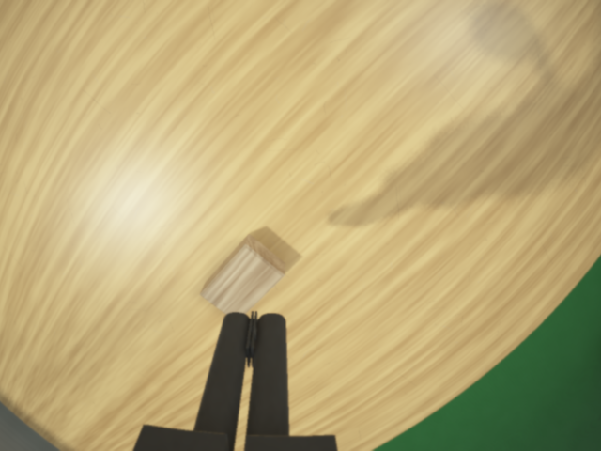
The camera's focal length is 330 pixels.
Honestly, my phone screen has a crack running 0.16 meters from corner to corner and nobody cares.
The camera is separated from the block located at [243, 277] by 0.202 meters.
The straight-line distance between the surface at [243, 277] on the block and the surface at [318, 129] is 0.104 meters.
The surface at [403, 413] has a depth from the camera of 0.282 meters.
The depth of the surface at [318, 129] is 0.197 meters.
